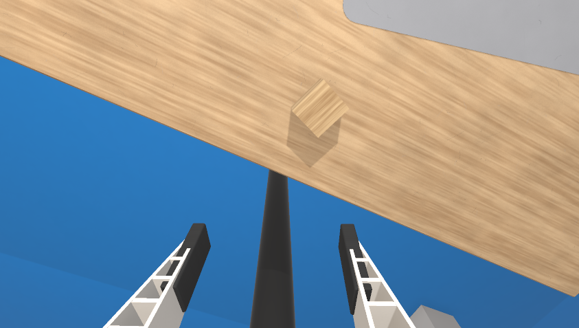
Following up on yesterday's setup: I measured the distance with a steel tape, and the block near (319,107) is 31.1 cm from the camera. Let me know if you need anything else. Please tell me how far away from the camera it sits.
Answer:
It's 31.1 cm away.
